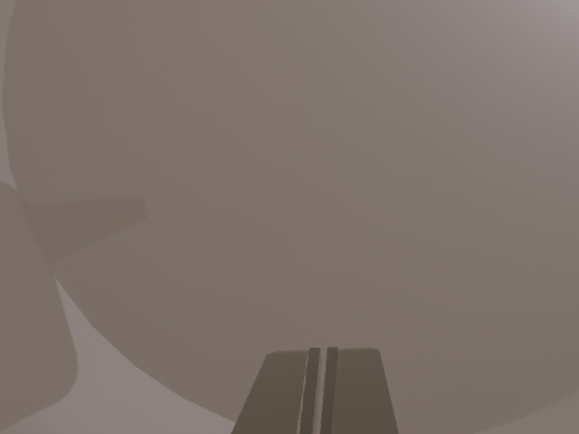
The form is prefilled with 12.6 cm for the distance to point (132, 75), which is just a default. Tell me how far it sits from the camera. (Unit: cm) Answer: 17 cm
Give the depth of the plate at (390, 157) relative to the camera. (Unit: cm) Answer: 17.5 cm
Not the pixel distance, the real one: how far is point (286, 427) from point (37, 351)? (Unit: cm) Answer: 10.4 cm
